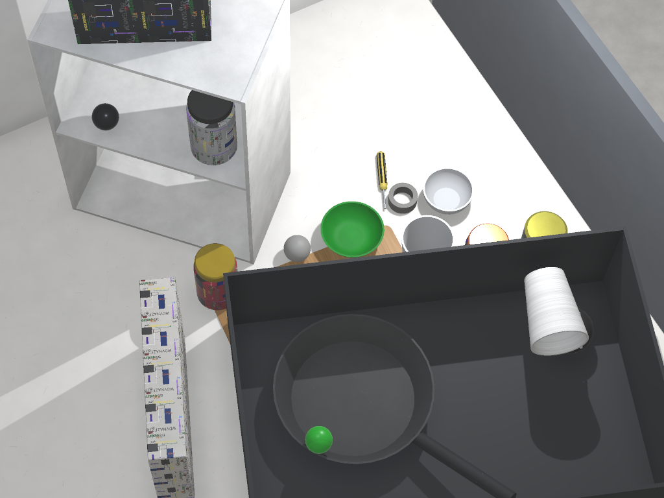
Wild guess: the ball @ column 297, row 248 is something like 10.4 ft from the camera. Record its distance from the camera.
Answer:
approximately 7.6 ft
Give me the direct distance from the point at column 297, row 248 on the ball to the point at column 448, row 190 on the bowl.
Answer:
approximately 0.9 ft
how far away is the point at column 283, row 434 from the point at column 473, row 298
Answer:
approximately 1.2 ft
